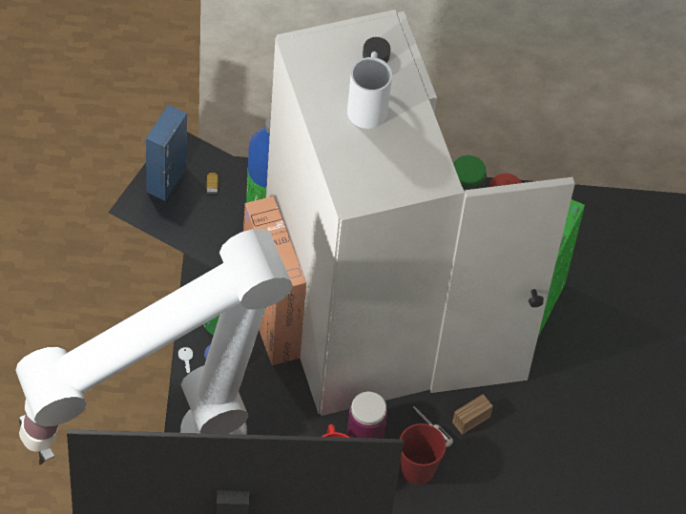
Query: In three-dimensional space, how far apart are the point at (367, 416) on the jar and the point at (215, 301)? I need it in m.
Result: 0.53 metres
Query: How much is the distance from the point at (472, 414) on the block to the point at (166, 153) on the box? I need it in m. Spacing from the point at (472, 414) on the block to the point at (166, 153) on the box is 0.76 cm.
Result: About 0.76 metres, going by the photo. Is 0.76 cm a typo?
